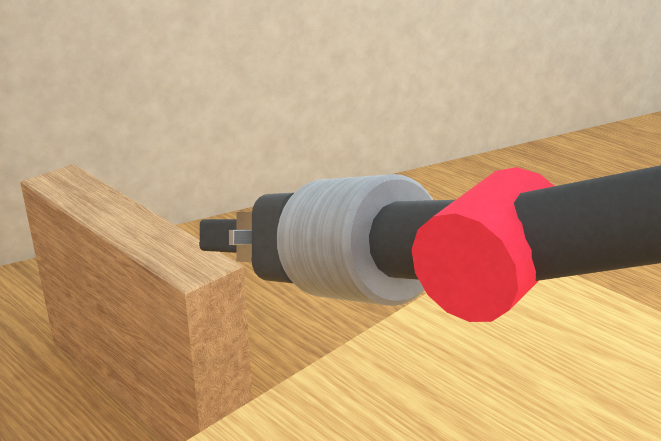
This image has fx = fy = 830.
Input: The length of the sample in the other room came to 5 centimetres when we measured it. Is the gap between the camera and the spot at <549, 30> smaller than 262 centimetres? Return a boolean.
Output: False
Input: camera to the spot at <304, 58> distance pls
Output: That's 288 centimetres.
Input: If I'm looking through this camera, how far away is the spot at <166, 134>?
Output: Looks like 277 centimetres.
